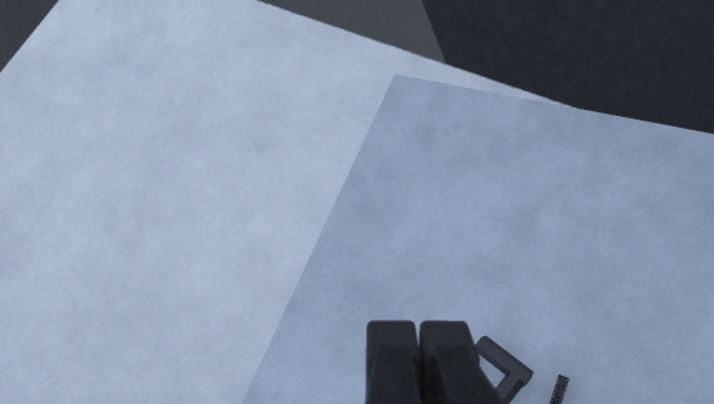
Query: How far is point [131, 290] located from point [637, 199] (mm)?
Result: 304 millimeters
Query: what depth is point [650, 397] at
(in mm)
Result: 317 millimeters
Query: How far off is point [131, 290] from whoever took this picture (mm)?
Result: 445 millimeters
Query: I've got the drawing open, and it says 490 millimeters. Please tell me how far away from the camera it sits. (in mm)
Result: 490 millimeters
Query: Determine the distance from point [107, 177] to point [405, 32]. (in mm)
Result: 1320 millimeters
